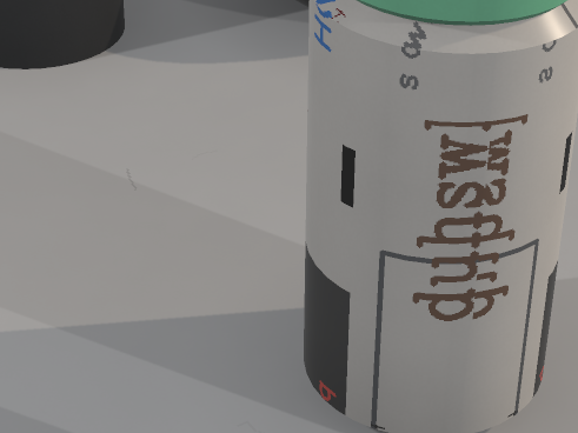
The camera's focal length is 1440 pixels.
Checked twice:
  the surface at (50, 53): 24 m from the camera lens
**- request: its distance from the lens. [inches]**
About 23.5 inches, going by the photo. Is 24 m a typo?

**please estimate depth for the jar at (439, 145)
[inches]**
13.9 inches

